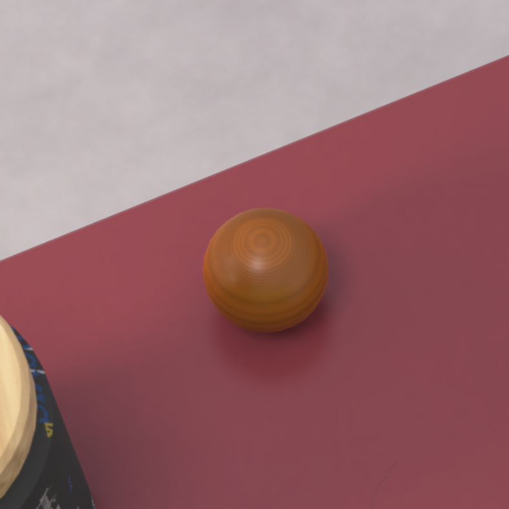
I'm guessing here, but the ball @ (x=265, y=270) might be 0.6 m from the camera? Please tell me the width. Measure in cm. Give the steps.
Depth ≈ 63.3 cm
Opposite edges: (204, 278), (327, 261)
Apparent size = √((327 − 204)² + (278 − 261)²) = 124 px
Focal length ≈ 1890 px
Actual size = depth × apparent size ÷ focal length = 63.3 × 124 ÷ 1890 = 4.2 cm
